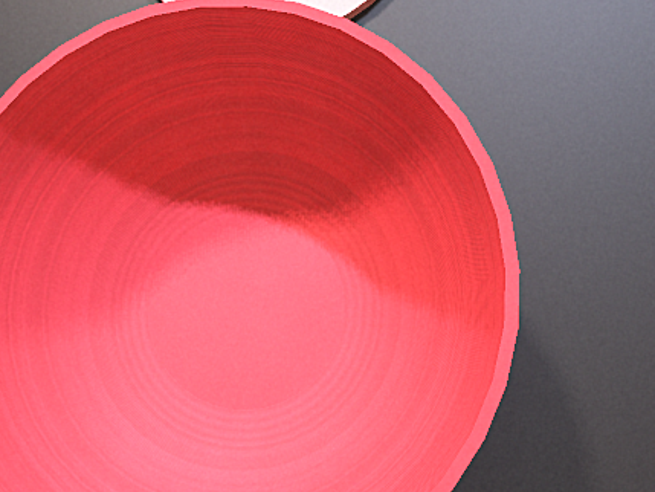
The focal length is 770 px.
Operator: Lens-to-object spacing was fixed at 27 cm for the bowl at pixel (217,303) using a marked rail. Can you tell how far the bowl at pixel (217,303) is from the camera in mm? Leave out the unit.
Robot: 270
